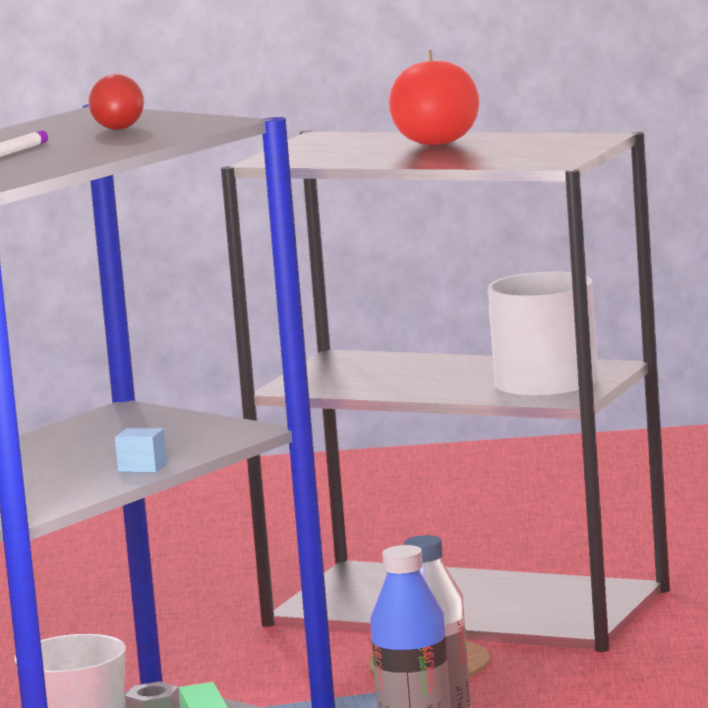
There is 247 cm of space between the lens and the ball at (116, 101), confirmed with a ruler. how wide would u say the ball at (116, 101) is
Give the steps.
Depth ≈ 247.0 cm, as given
Opposite edges: (88, 101), (144, 101)
Size in pixels = 144 − 88 = 56 px
Focal length ≈ 3240 px
Real size = depth × size in pixels / focal length = 247.0 × 56 / 3240 = 4.3 cm
